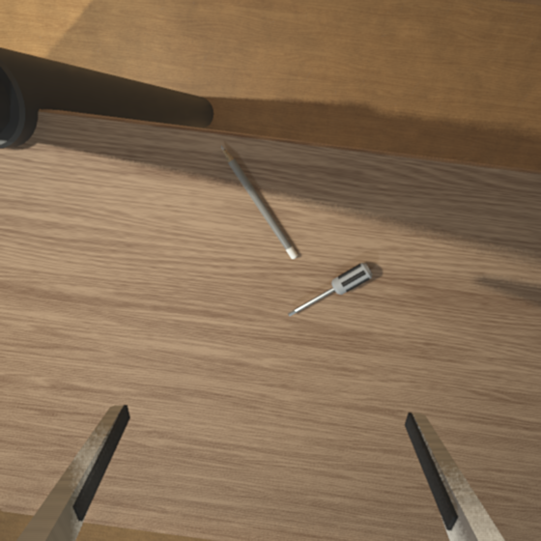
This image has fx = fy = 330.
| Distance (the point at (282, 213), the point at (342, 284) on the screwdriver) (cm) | 9.9 |
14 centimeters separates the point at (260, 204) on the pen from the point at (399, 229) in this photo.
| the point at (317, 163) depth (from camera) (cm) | 30.4 |
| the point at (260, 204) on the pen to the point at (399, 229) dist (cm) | 14 |
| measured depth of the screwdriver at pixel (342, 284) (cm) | 33.4 |
